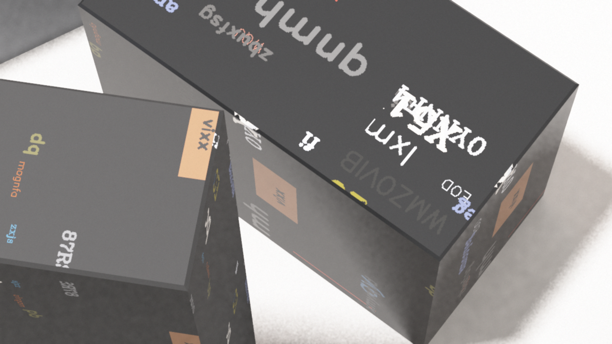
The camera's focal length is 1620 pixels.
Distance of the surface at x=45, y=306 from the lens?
Approx. 13 inches.
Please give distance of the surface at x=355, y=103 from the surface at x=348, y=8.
Approx. 1.1 inches.
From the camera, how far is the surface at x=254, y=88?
Approx. 16.8 inches.
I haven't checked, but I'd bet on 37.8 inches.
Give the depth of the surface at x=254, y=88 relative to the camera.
Approx. 16.8 inches.
